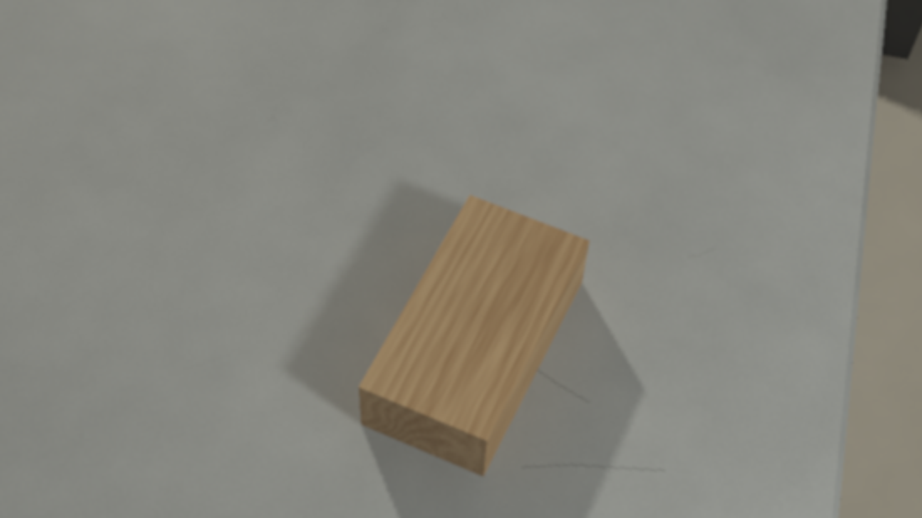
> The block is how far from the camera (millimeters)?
Roughly 359 mm.
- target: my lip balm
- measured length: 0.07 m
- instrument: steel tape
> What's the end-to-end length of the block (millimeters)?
Roughly 68 mm.
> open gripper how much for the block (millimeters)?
Roughly 37 mm.
